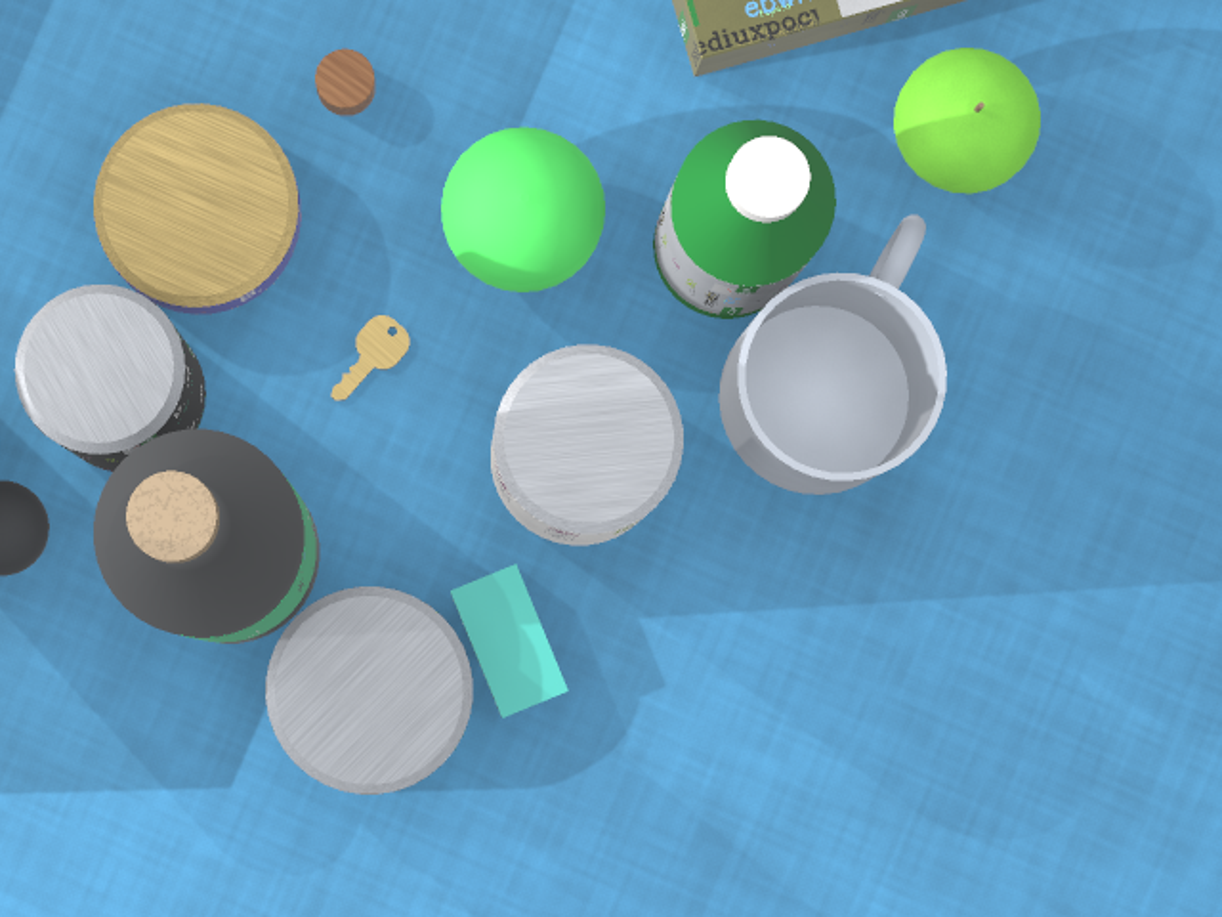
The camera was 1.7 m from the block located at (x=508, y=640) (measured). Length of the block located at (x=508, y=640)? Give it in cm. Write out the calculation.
Depth = 170.0 cm (your figure)
Edges: (482, 577), (535, 704)
Size in the image = √((535 - 482)² + (704 - 577)²) = 138 px
Focal length ≈ 3420 px
Real size = depth · size in the image / focal length = 170.0 · 138 / 3420 = 6.9 cm
